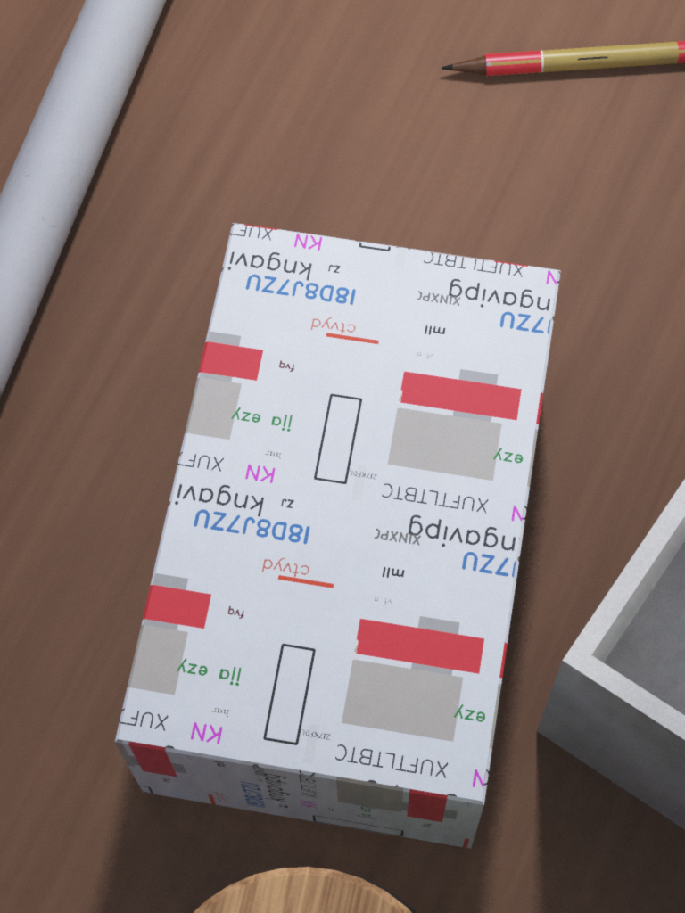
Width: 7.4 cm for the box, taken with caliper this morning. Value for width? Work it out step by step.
Physical size = 7.4 cm (your figure)
There's nothing to calculate: the width is 7.4 cm.
